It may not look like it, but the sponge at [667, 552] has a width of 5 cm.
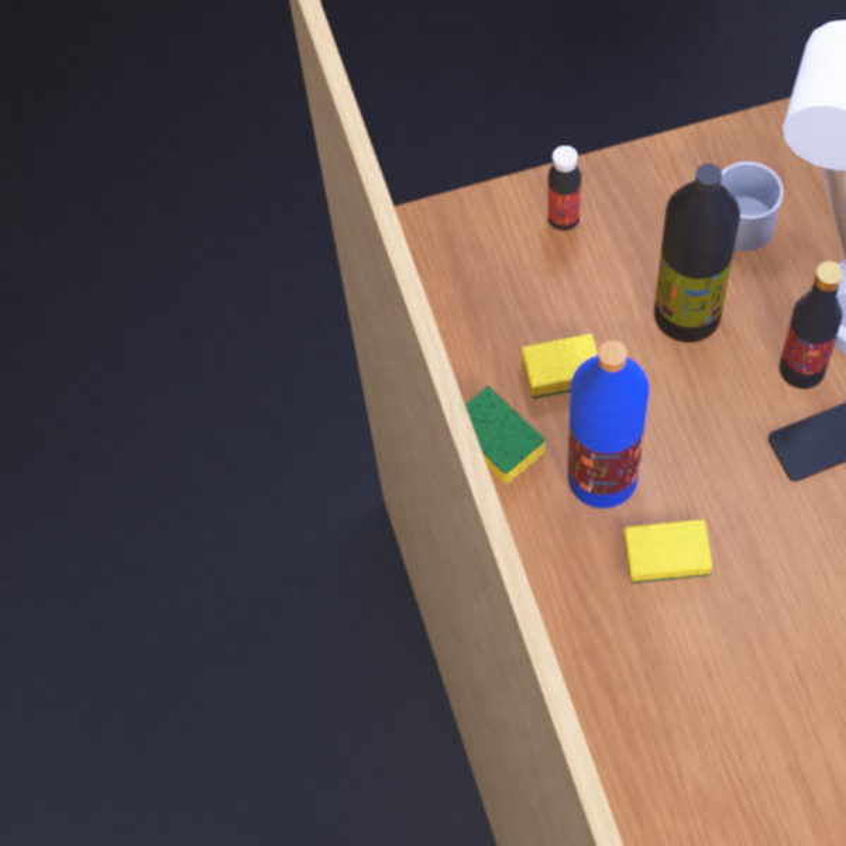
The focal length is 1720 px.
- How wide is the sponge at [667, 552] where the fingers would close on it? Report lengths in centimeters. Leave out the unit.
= 5
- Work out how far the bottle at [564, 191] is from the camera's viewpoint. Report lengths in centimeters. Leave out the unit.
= 163
